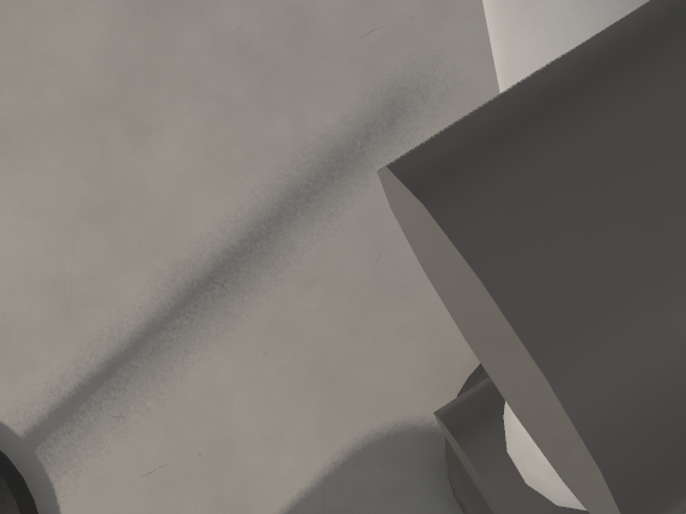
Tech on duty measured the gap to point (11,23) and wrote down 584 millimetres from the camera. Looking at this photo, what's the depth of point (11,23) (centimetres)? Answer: The depth of point (11,23) is 58.4 centimetres.
